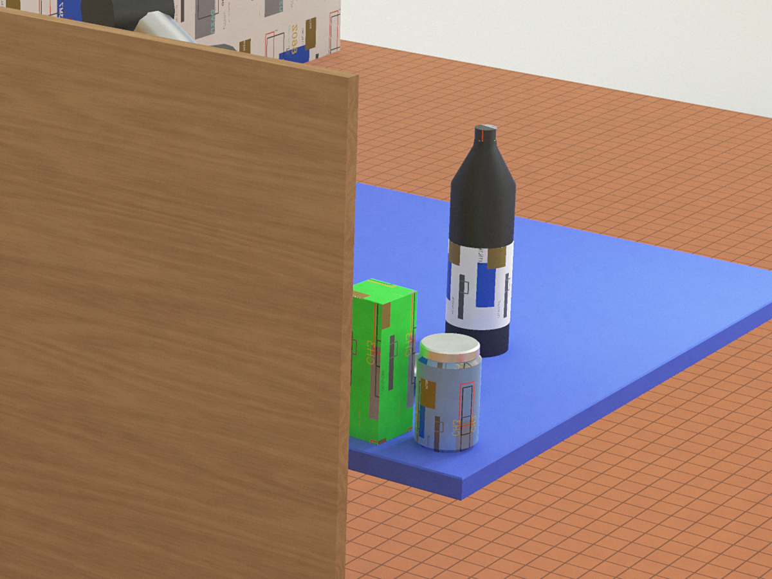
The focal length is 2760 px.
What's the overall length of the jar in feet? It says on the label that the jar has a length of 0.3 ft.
0.3
